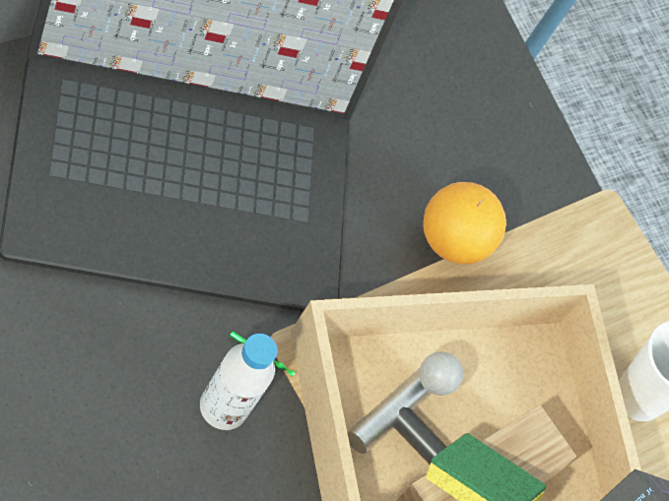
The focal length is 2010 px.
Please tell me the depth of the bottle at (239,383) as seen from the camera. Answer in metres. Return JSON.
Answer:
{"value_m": 1.83}
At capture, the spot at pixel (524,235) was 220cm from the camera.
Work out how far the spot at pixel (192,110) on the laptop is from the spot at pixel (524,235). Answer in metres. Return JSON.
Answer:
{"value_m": 0.39}
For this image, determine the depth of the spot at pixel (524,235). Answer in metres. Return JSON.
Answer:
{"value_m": 2.2}
